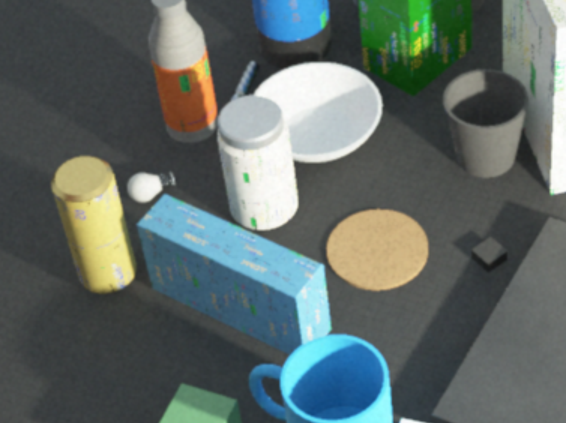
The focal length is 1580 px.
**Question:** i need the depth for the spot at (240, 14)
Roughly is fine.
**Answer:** roughly 1.7 m

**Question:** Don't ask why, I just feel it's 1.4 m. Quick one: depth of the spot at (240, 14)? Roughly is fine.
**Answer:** roughly 1.7 m

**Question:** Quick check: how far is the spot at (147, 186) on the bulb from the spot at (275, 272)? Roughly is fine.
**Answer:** roughly 0.2 m

